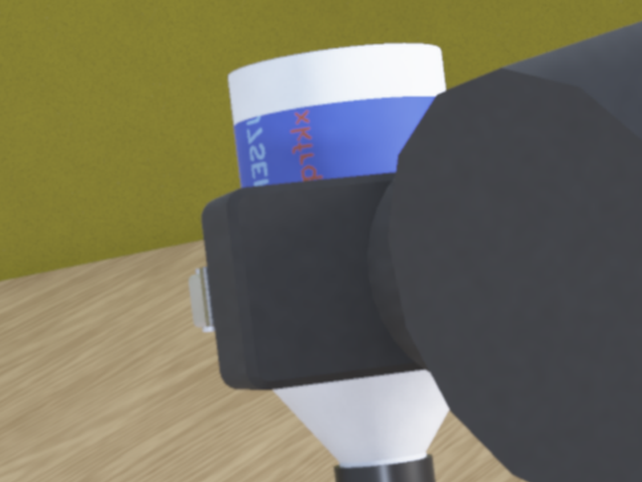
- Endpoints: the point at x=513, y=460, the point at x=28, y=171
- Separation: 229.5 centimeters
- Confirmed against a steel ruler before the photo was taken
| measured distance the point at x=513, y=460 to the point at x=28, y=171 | 229.5 centimeters |
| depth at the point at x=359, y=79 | 46 centimeters |
